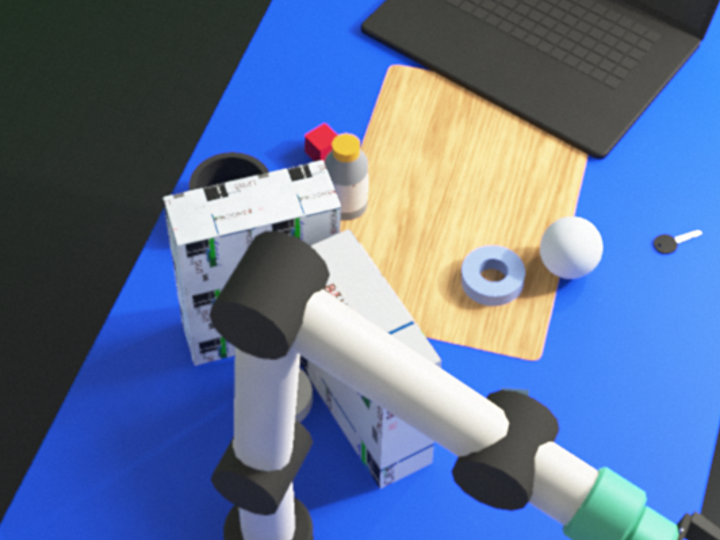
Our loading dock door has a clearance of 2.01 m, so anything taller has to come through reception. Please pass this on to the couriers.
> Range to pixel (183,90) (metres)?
3.09
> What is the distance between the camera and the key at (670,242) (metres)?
1.72
